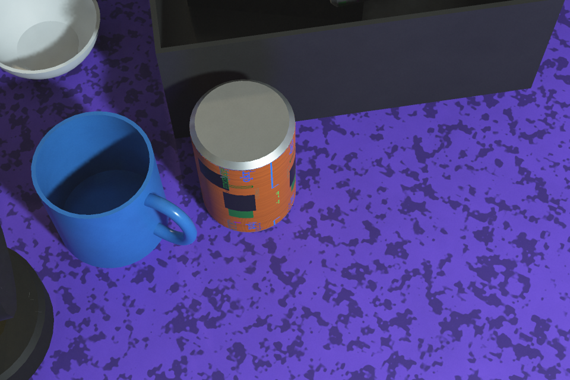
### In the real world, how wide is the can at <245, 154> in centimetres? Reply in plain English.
For the can at <245, 154>, the width is 7.2 cm.

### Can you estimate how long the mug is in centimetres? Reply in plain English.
Along its longest axis, the mug measures 12.2 cm.

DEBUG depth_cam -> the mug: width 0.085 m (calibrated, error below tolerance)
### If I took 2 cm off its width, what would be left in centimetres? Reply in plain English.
That would be 6.5 cm.

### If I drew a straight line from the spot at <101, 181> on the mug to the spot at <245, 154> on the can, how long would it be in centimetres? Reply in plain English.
The straight-line distance between the spot at <101, 181> on the mug and the spot at <245, 154> on the can is 16.4 cm.

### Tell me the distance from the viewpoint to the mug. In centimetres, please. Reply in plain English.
The mug sits 77.3 cm from the camera.

